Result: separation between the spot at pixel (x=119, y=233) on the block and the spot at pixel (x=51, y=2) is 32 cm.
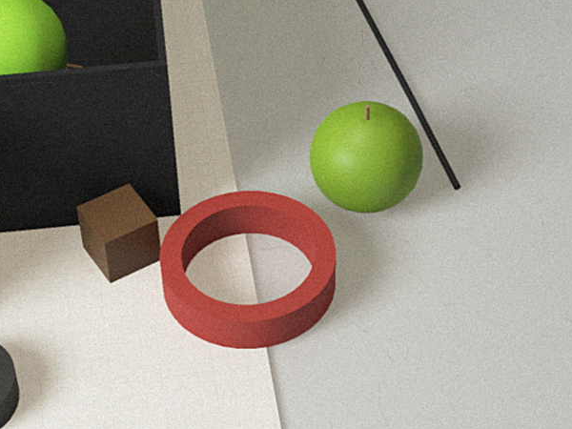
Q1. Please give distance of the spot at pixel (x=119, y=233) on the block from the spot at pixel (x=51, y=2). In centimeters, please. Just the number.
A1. 32

